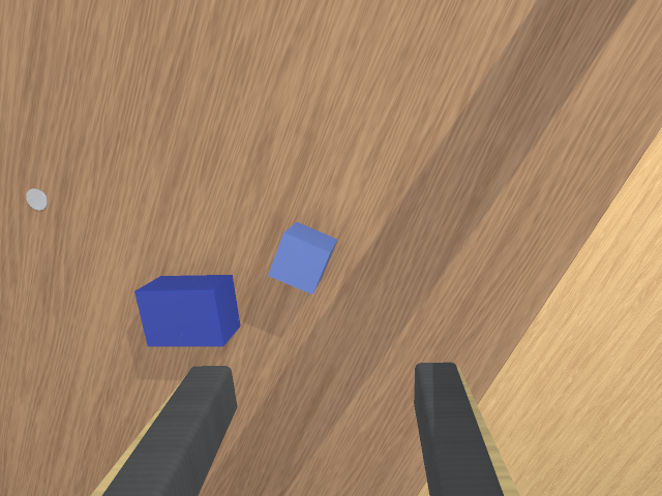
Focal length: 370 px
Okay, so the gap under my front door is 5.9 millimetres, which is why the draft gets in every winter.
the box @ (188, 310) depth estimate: 414 millimetres
